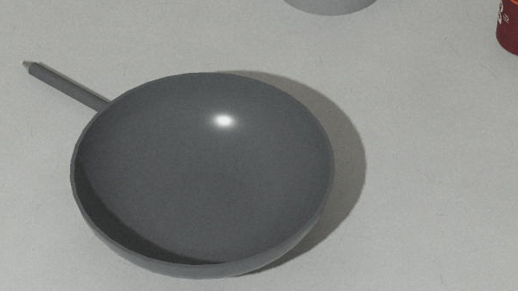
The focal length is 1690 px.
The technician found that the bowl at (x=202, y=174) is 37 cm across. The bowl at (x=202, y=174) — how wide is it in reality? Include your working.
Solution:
Physical size ≈ 37.0 cm (from the question)
Answer: 37.0 cm
